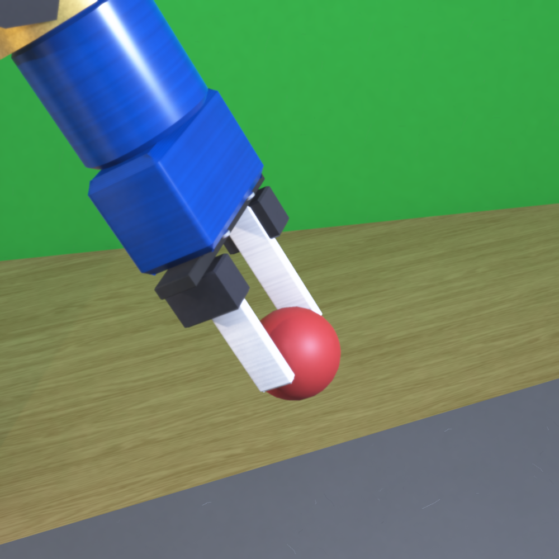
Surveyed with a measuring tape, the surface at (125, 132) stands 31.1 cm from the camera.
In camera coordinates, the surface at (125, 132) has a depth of 31.1 cm.
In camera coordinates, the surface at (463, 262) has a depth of 217.3 cm.
